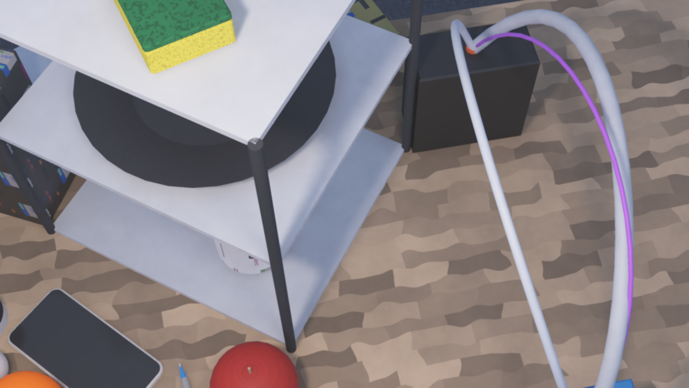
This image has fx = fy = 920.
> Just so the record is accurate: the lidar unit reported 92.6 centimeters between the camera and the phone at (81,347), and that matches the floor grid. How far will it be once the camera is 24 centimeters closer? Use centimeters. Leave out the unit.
68.6
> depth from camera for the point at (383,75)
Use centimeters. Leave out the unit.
86.7
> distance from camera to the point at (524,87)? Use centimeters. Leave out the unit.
97.3
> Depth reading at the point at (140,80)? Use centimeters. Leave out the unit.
63.9
